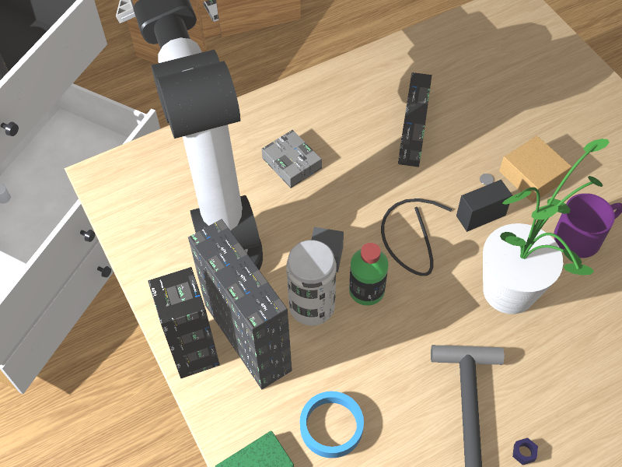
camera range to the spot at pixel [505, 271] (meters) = 1.28
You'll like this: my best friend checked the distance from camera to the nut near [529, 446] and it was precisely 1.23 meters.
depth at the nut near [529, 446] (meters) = 1.23
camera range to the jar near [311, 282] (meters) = 1.23
